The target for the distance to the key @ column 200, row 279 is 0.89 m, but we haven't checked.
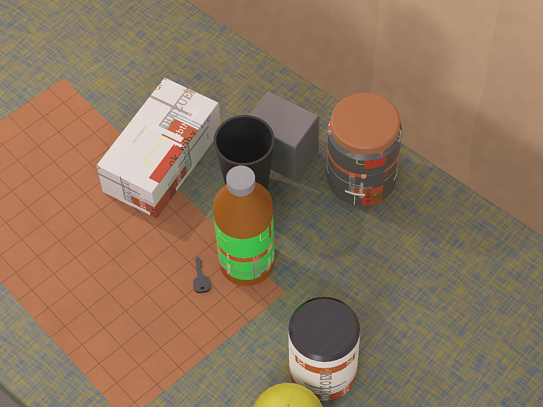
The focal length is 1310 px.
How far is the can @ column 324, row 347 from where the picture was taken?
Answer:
1.34 m
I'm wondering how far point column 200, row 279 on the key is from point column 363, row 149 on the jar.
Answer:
0.24 m
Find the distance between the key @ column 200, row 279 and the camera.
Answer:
1.5 m
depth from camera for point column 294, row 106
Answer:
1.54 m
